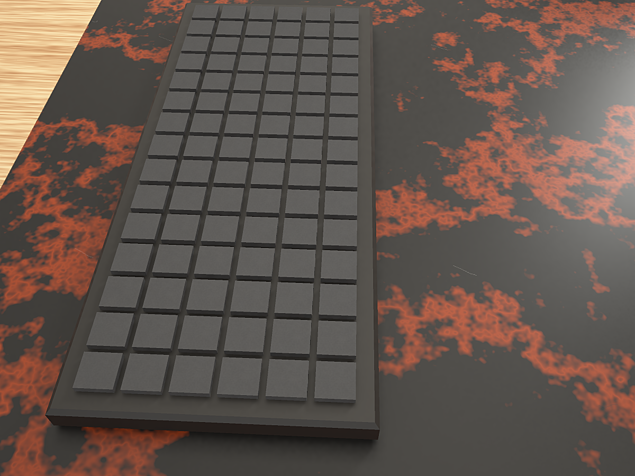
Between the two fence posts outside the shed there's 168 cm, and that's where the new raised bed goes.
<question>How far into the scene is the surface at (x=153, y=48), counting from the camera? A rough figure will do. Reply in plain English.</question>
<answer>I'd estimate 42 cm.</answer>
